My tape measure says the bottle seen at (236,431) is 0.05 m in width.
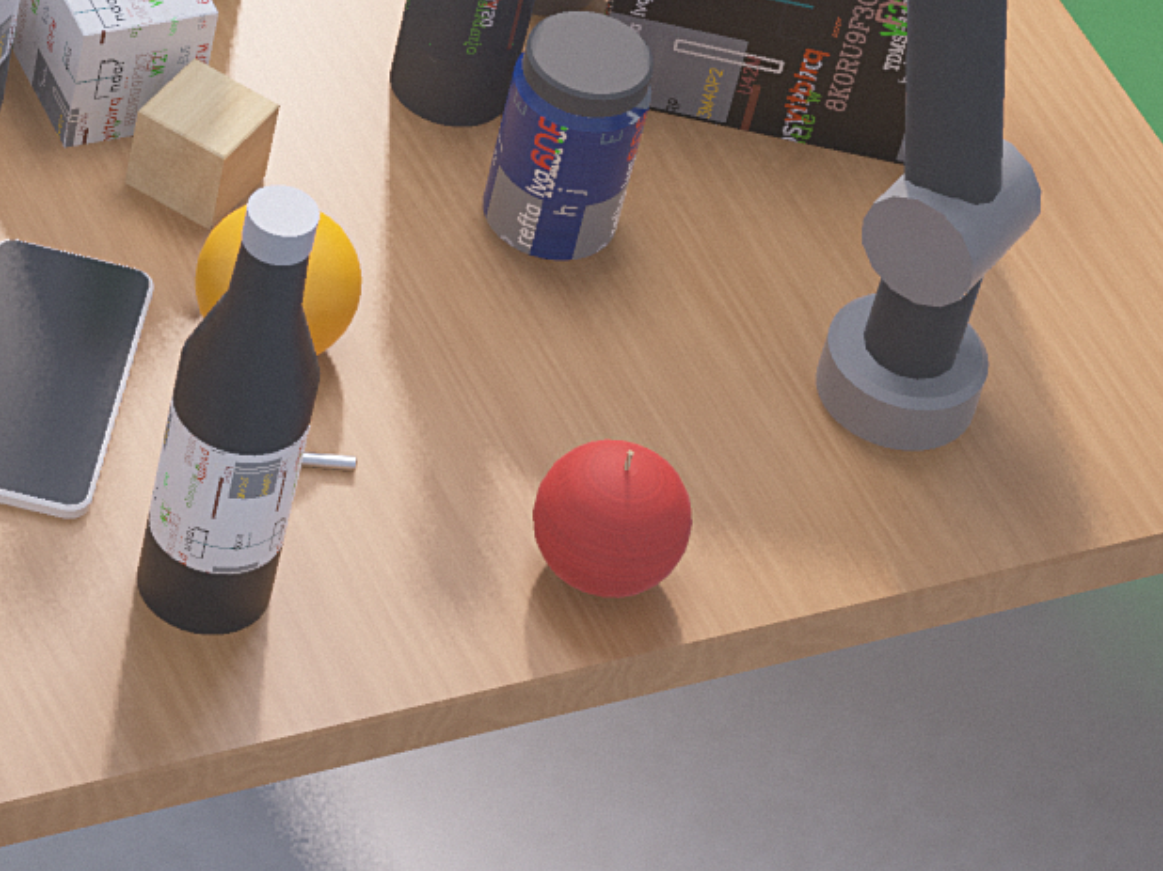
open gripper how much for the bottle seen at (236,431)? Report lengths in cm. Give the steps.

Actual size ≈ 5.0 cm (from the question)
Answer: 5.0 cm
